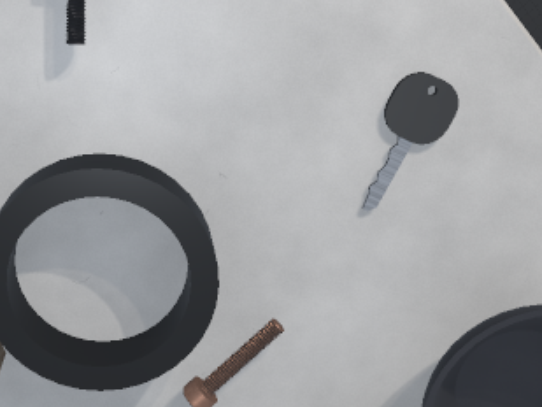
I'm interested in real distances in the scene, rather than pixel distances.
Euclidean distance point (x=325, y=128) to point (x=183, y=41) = 7cm
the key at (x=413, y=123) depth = 36cm
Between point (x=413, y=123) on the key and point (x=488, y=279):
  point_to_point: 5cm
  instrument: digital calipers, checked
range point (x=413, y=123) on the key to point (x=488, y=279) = 5cm
